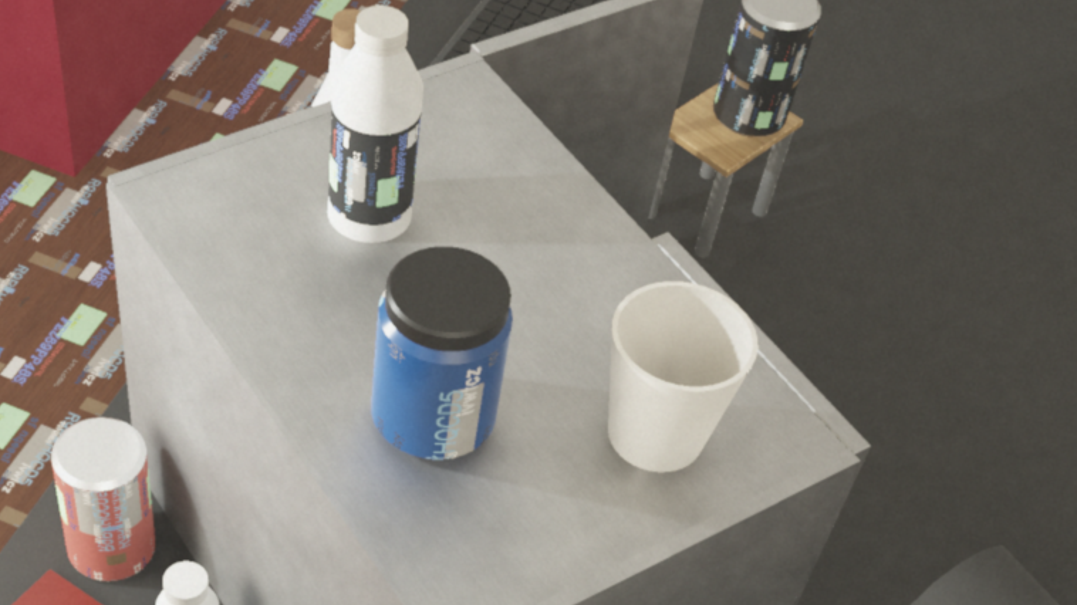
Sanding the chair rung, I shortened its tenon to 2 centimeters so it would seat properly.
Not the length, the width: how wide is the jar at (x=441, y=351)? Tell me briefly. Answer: For the jar at (x=441, y=351), the width is 7.1 centimeters.
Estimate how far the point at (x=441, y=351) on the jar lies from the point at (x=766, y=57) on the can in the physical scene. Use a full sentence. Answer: A string stretched from the point at (x=766, y=57) on the can to the point at (x=441, y=351) on the jar would measure 62.9 centimeters.
